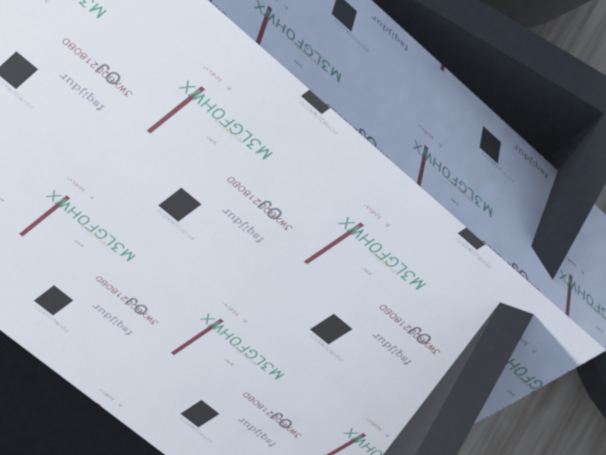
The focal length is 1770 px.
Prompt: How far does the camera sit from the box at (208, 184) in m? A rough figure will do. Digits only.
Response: 0.54

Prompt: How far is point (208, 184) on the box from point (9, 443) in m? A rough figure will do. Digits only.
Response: 0.24

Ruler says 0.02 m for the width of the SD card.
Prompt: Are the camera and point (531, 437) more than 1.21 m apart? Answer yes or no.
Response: no

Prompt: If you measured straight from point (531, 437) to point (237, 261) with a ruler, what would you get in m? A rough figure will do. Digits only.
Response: 0.25

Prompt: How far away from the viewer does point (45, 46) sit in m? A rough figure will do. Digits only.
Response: 0.52

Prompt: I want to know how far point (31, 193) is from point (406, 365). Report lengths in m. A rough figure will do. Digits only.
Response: 0.13

